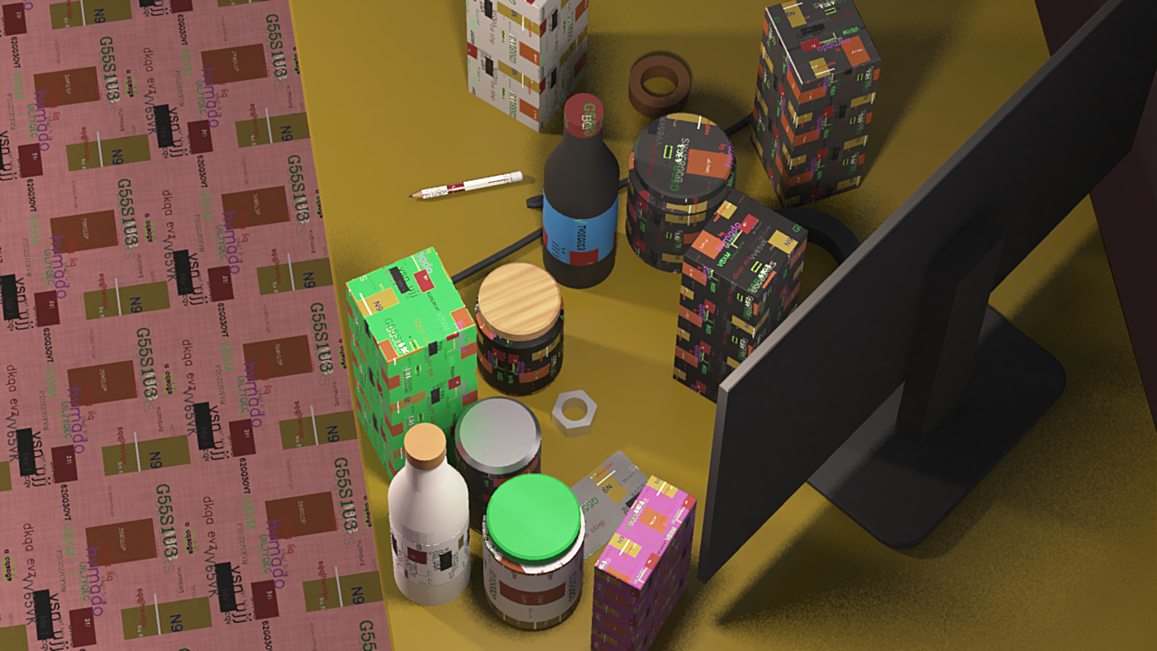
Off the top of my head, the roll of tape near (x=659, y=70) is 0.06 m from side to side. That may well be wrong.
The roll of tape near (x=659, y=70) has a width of 0.05 m.
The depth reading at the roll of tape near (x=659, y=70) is 2.82 m.
